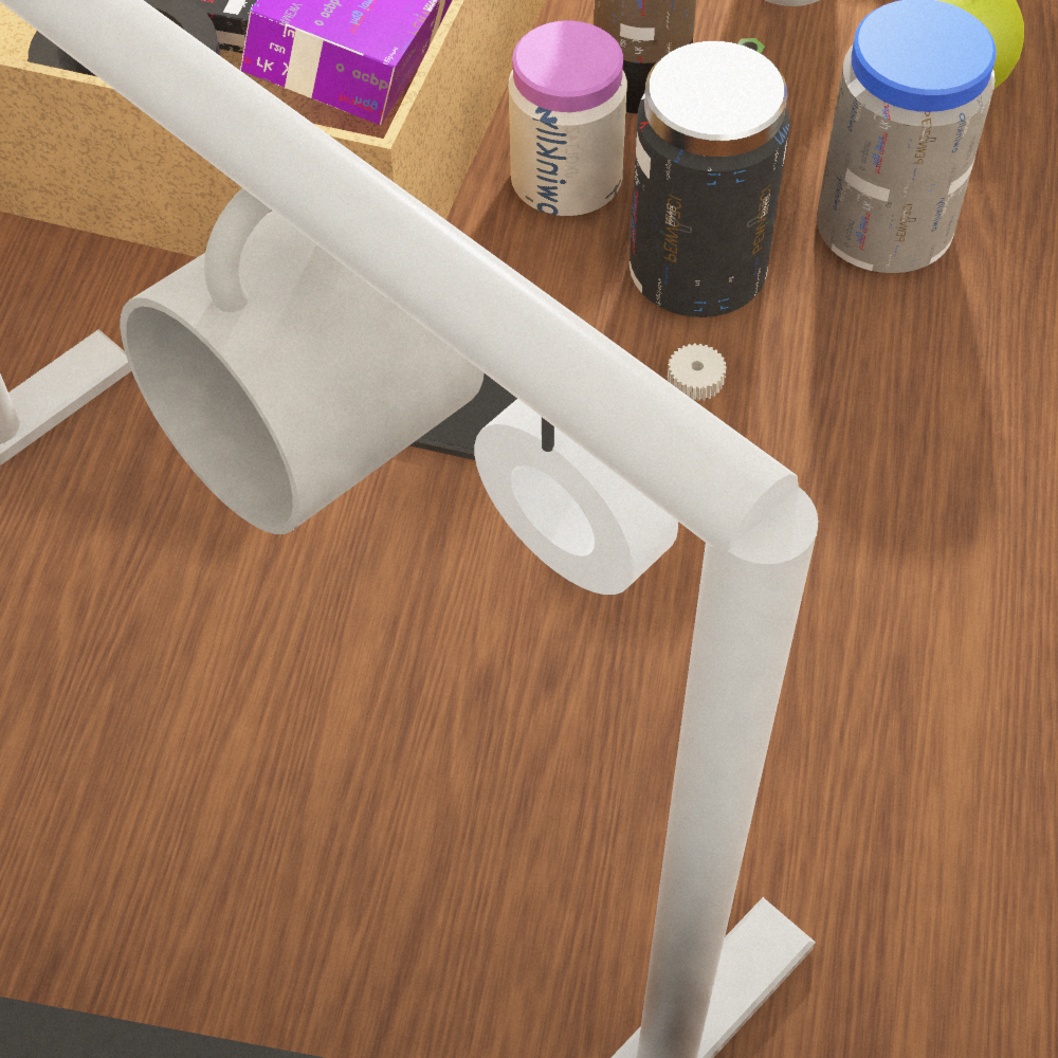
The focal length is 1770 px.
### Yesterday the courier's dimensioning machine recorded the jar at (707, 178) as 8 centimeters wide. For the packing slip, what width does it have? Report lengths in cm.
8 centimeters

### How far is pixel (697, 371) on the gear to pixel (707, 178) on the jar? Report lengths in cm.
12 centimeters

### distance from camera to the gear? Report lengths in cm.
102 centimeters

